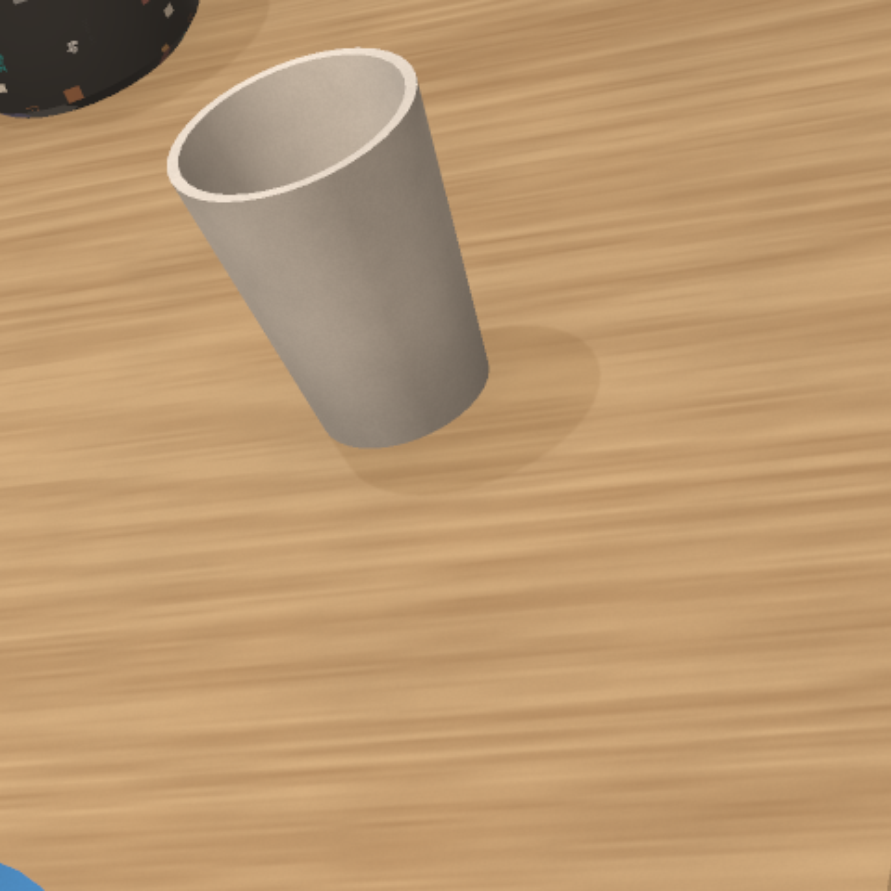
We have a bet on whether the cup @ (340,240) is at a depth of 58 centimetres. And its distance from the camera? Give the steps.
Actual size ≈ 9.9 cm
Edges: (276, 65), (376, 446)
Size in pixels = sqrt((376 - 276)^2 + (446 - 65)^2) = 394 px
Focal length ≈ 3030 px
Distance = focal length * actual size / size in pixels = 3030 * 9.9 / 394 = 76.1 cm
